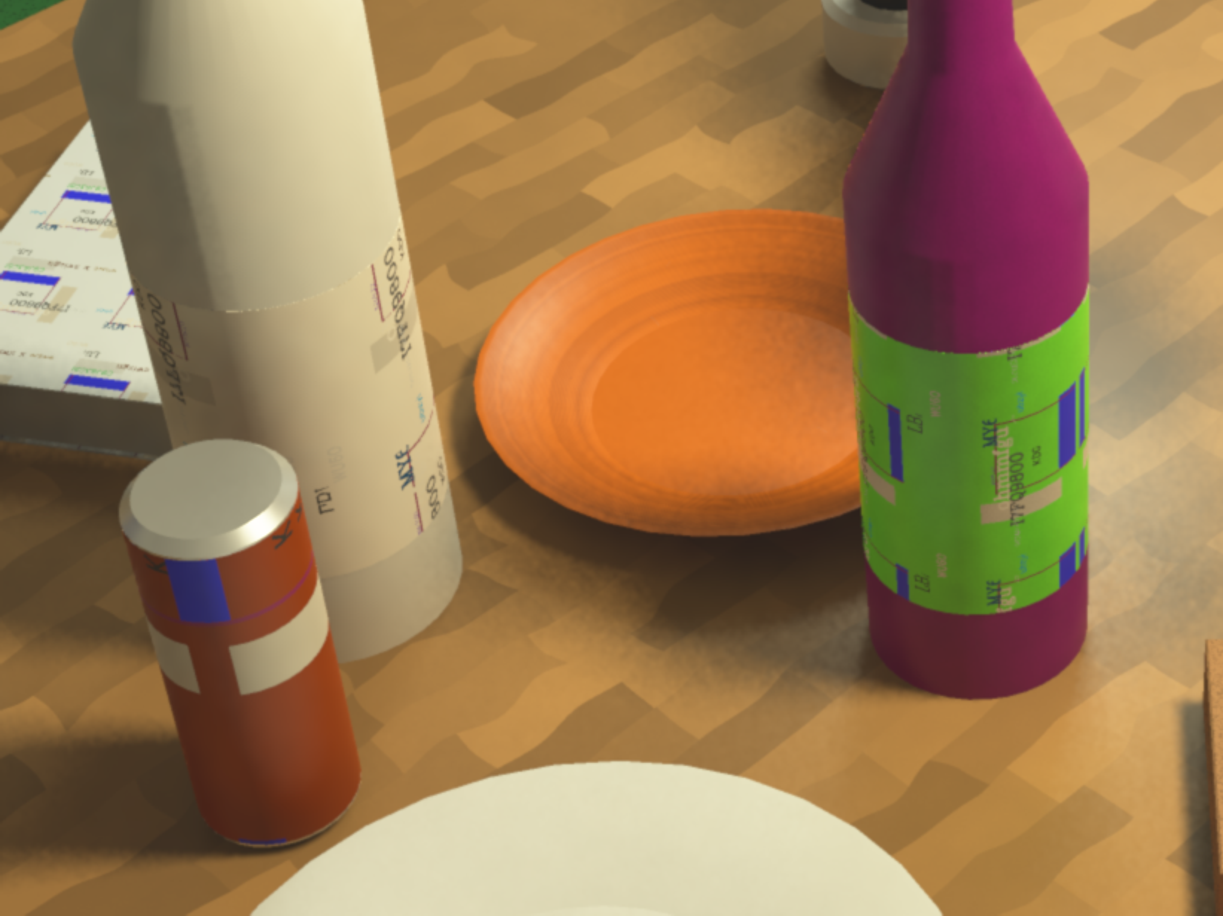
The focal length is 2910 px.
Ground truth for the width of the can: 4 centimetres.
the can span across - 4 centimetres
